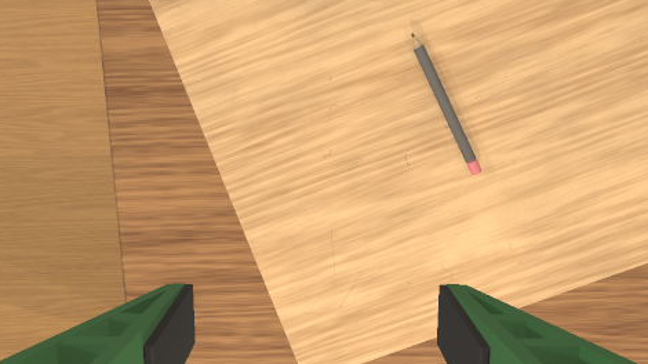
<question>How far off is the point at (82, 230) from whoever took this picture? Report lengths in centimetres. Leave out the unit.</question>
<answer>106.2</answer>
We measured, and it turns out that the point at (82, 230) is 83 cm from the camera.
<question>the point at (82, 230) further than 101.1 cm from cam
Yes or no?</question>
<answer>No</answer>
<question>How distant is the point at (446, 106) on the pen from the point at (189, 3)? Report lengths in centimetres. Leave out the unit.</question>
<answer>13.7</answer>
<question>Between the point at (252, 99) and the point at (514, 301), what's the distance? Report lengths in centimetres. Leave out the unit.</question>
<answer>17.9</answer>
